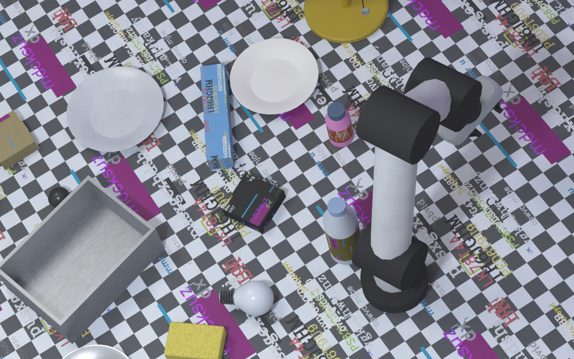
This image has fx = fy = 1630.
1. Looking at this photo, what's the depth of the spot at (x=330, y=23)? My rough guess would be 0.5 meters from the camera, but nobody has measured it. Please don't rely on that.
2.96 meters.
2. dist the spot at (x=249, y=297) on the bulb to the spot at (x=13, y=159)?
0.54 meters.
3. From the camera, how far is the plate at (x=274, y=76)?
2.94 meters.
